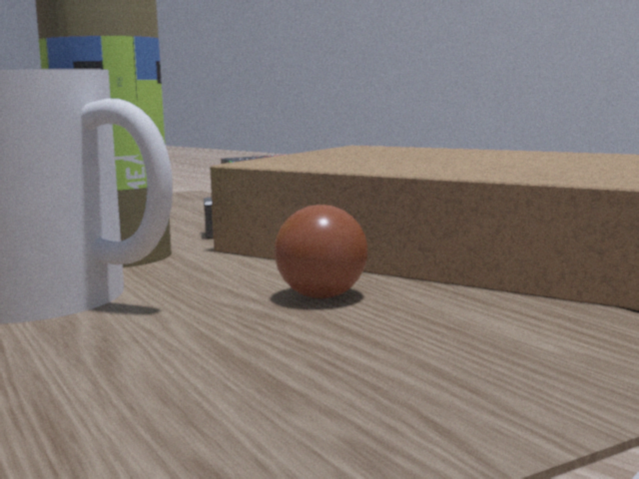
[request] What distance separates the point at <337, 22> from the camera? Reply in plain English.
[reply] Relative to the camera, the point at <337, 22> sits at a depth of 3400 millimeters.
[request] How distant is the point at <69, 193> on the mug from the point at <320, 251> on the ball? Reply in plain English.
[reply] Between the point at <320, 251> on the ball and the point at <69, 193> on the mug, the distance is 103 millimeters.
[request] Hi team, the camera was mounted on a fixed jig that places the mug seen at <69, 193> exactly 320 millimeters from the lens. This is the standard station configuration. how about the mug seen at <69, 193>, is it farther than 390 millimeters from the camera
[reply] No
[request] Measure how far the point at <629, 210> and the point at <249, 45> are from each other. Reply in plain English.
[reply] In the real scene, the point at <629, 210> and the point at <249, 45> are separated by 3568 millimeters, point to point.
